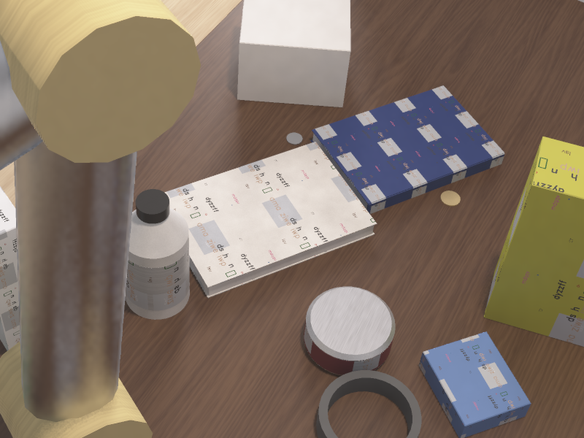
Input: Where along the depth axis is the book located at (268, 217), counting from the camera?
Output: 105.5 centimetres
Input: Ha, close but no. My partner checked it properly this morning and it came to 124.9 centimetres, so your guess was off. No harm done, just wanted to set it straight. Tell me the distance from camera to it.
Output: 124.9 centimetres
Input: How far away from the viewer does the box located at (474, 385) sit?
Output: 110.3 centimetres
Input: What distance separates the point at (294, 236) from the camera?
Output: 123.2 centimetres
